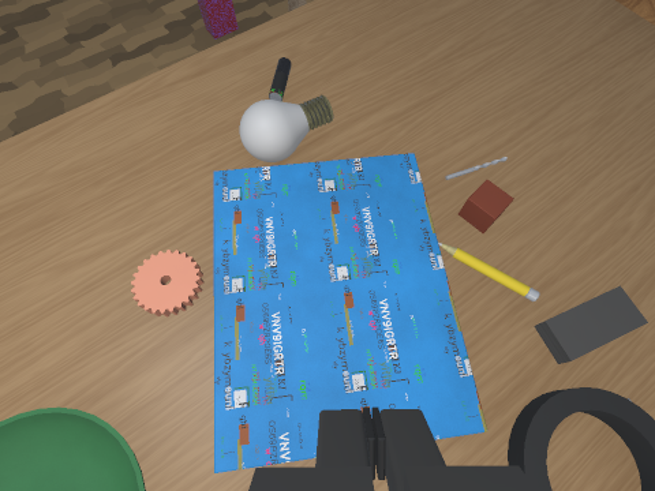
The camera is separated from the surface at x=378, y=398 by 26 cm.
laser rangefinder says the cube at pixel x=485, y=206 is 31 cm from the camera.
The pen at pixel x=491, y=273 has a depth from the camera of 31 cm.
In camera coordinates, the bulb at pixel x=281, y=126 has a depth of 32 cm.
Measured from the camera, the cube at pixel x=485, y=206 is 31 cm away.
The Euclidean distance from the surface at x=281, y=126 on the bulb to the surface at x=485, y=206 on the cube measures 18 cm.
